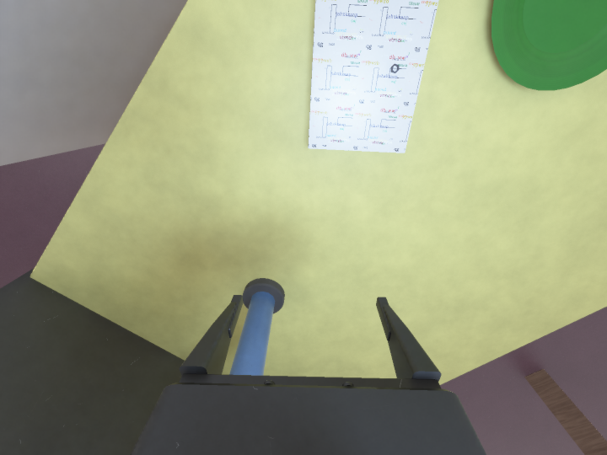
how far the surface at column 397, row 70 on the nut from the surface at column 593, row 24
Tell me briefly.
Around 25.6 cm, point to point.
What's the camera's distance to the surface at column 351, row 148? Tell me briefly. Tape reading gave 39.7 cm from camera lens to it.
39.7 cm from the camera.
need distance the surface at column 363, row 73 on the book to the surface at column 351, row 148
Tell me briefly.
It comes to 10.3 cm.
